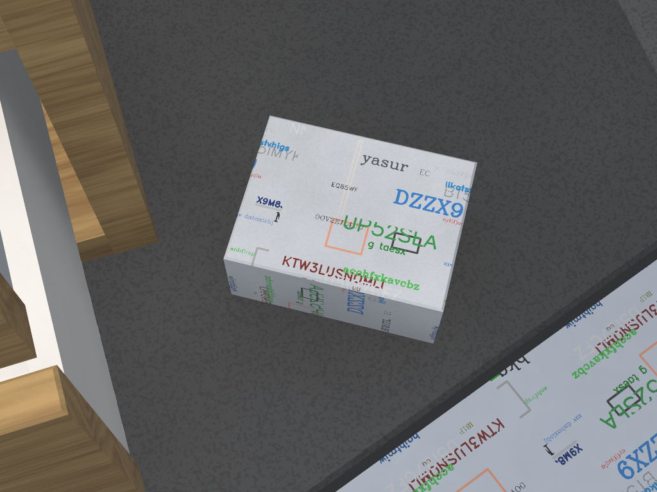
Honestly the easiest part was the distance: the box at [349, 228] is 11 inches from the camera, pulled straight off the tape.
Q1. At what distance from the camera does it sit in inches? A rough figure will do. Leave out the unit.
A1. 11

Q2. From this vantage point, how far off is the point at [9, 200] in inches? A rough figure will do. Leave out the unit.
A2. 9

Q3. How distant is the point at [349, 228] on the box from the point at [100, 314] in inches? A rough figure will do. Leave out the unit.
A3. 3

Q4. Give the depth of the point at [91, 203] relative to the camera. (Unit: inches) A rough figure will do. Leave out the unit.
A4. 11

